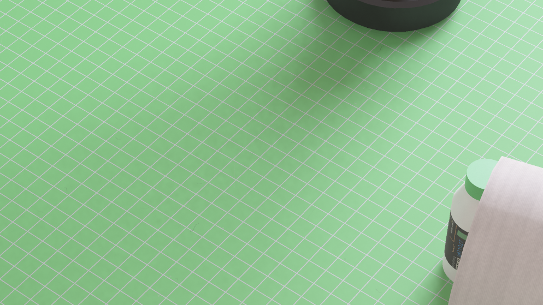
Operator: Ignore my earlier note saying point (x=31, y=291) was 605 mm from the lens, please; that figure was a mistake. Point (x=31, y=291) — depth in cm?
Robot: 114.1cm.
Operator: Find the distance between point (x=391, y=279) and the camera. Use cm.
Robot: 115.5cm.
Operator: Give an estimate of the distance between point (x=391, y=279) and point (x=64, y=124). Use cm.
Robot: 30.5cm.
